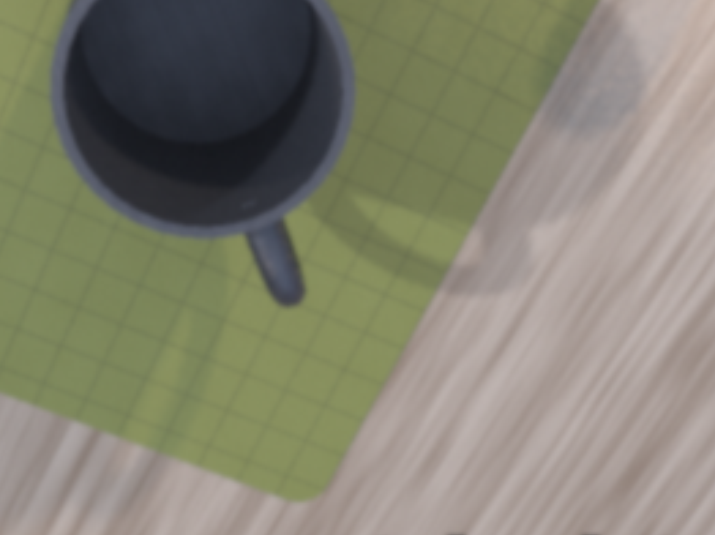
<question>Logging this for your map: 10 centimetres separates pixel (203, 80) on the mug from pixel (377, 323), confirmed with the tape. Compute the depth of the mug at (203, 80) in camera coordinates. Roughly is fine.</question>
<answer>Roughly 40 centimetres</answer>
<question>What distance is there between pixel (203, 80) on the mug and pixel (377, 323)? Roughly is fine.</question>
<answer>10 centimetres</answer>
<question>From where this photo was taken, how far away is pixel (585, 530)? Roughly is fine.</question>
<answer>Roughly 48 centimetres</answer>
